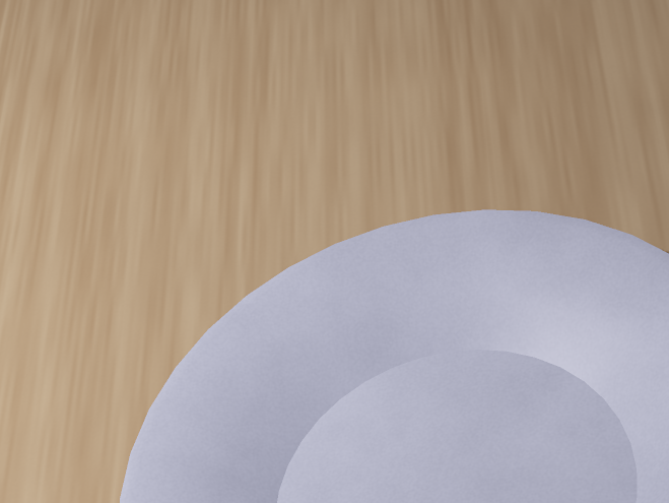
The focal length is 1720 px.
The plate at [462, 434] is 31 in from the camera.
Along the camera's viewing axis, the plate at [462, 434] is 31 in out.
